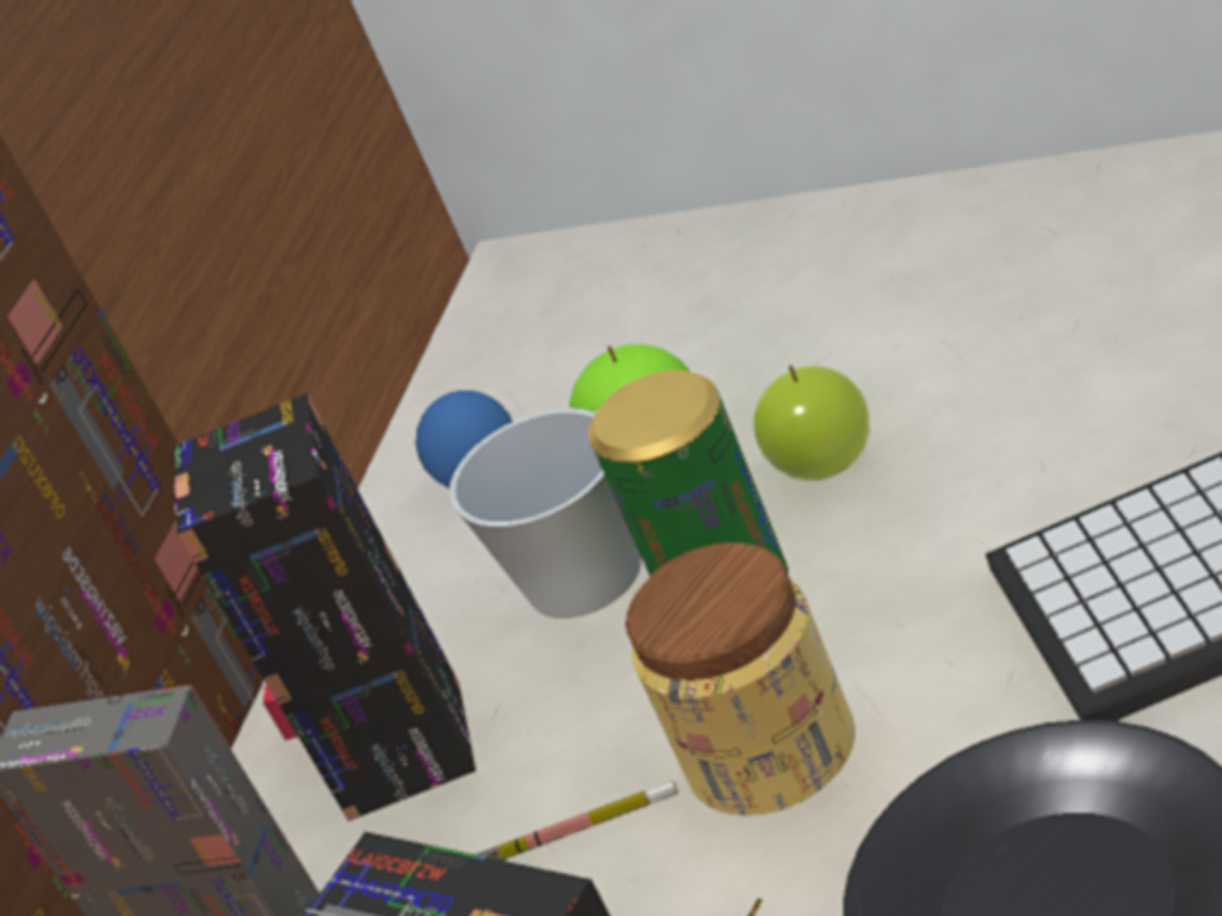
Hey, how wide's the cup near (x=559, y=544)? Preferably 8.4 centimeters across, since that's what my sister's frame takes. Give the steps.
Distance ≈ 124.0 cm
Edges: (480, 540), (613, 497)
Size in pixels = √((613 - 480)² + (540 - 497)²) = 140 px
Focal length ≈ 2480 px
Physical size = distance · size in pixels / focal length = 124.0 · 140 / 2480 = 7.0 cm
